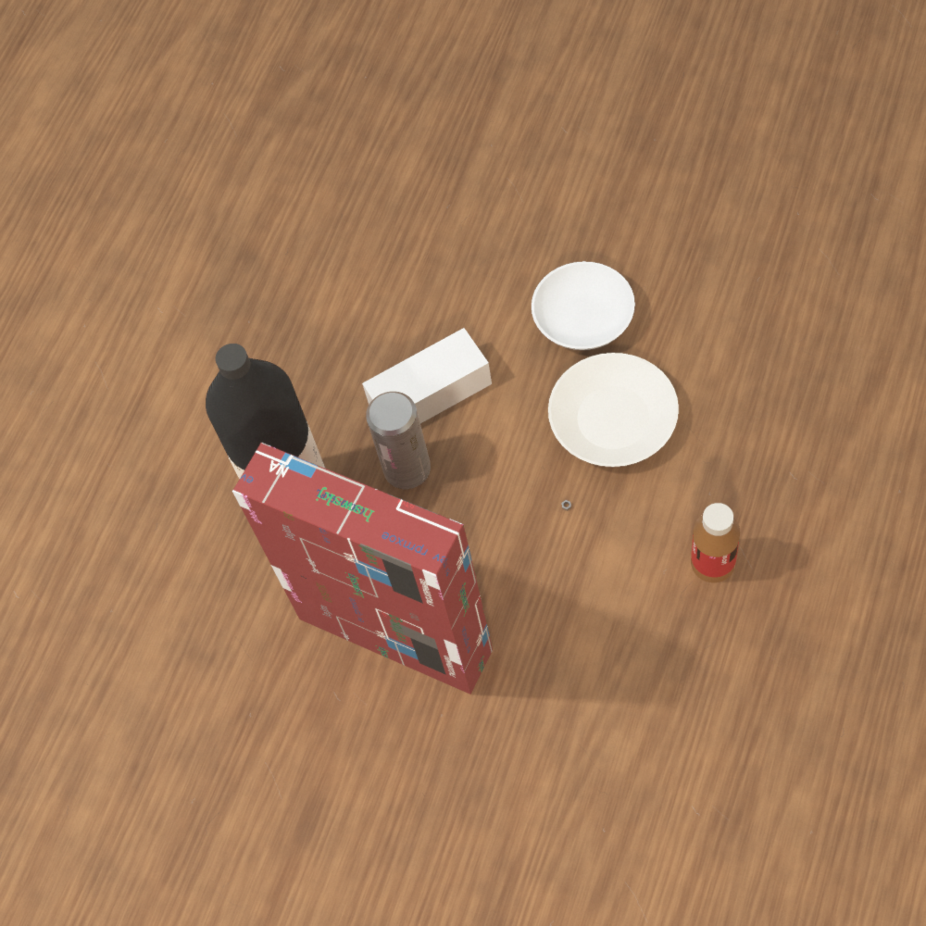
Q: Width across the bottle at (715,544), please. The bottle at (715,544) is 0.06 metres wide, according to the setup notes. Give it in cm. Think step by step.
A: Actual size ≈ 6.0 cm (your figure)
There's nothing to calculate: the width is 6.0 cm.
